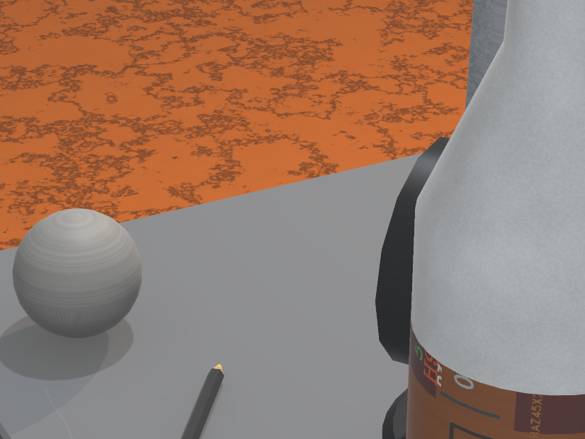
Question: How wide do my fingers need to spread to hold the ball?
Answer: 2.2 inches.

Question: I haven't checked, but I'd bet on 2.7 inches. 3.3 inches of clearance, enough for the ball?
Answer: Yes.

